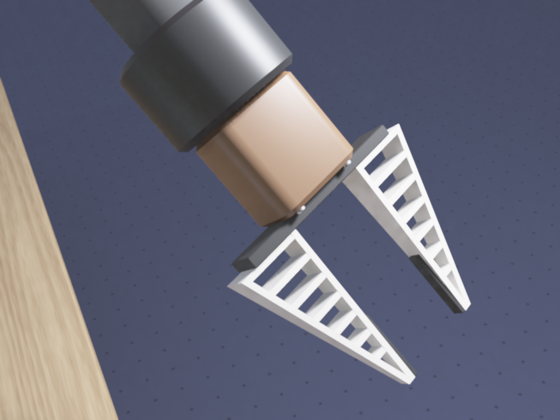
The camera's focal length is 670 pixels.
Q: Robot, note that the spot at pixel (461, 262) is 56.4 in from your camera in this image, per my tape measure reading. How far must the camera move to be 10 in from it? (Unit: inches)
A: 46.4 in.
